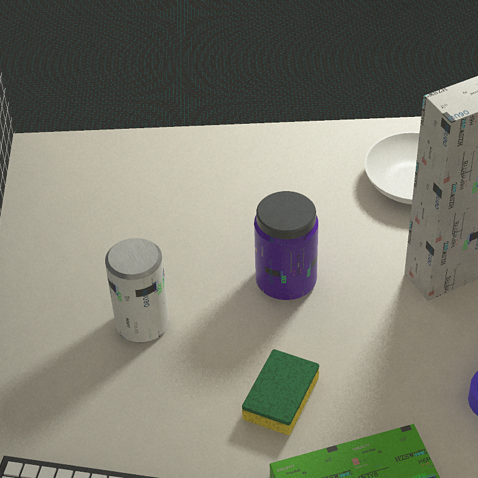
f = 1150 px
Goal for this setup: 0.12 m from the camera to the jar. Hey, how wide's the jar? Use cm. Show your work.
Distance from the camera ≈ 139.0 cm
Opposite edges: (254, 245), (317, 245)
Span in pixels = 317 − 254 = 63 px
Real span = distance from the camera × span in pixels / focal length = 139.0 × 63 / 1150 = 7.6 cm
